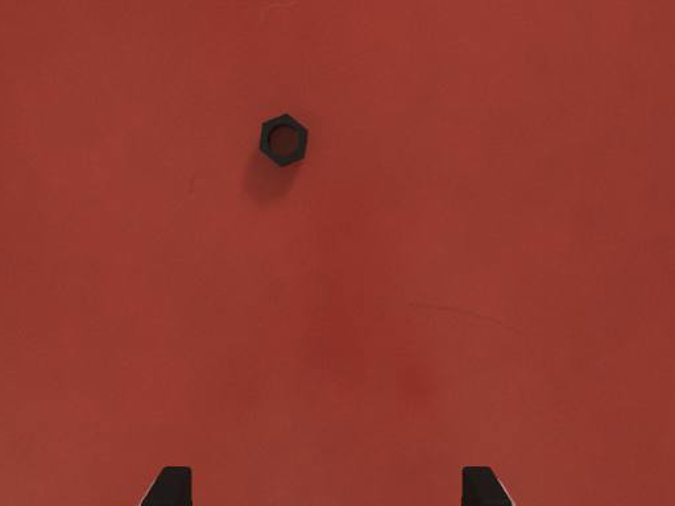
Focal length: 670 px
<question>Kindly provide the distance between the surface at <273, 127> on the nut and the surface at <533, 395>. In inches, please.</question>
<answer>4.3</answer>
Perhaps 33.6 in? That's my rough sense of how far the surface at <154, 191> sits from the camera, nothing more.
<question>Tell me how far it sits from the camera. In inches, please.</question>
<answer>7.8</answer>
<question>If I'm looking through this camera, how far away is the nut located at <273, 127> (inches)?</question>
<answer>7.5</answer>
